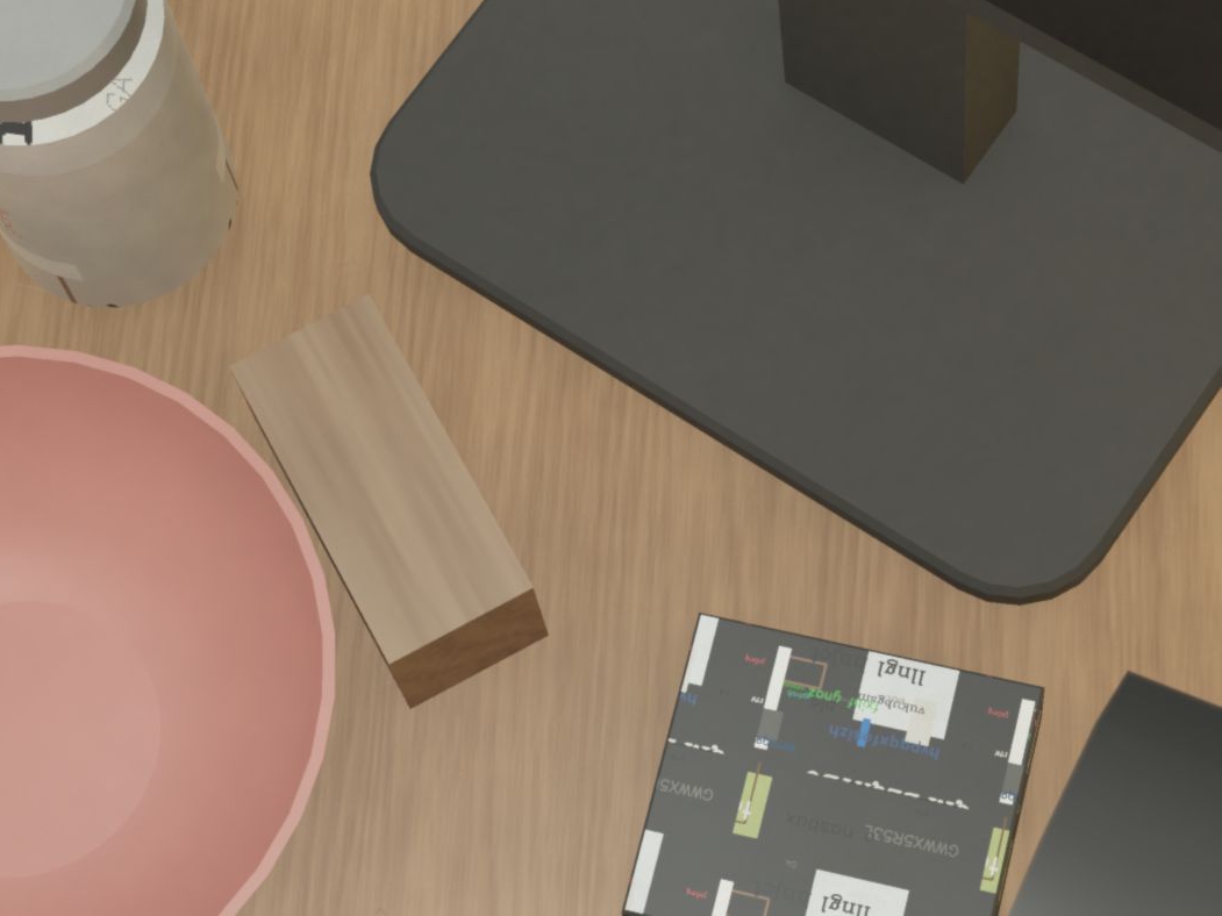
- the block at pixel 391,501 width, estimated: 4 cm
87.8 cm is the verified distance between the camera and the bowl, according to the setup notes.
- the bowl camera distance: 87.8 cm
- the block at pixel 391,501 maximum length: 9.6 cm
